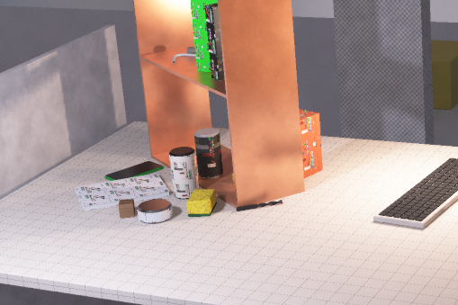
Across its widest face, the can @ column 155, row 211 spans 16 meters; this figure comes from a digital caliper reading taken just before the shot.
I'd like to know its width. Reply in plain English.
I think there's been a mix-up: it looks like 0.08 meters, not 16 meters.

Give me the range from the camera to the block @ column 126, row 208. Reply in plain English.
The block @ column 126, row 208 sits about 3.1 meters away.

